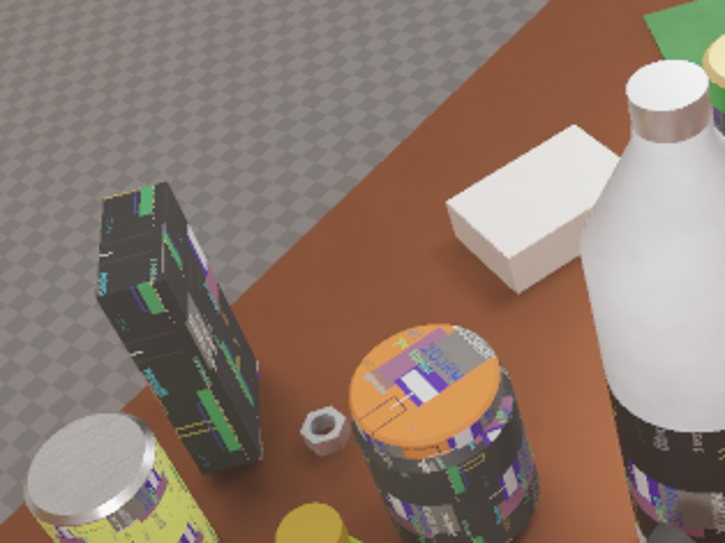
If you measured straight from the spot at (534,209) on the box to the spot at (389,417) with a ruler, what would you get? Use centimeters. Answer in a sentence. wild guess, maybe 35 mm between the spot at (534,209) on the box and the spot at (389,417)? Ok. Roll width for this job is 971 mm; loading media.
Taking depth into account, the spot at (534,209) on the box and the spot at (389,417) are 24.5 centimetres apart.
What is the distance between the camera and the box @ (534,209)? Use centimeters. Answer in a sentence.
Along the camera's viewing axis, the box @ (534,209) is 85 centimetres out.
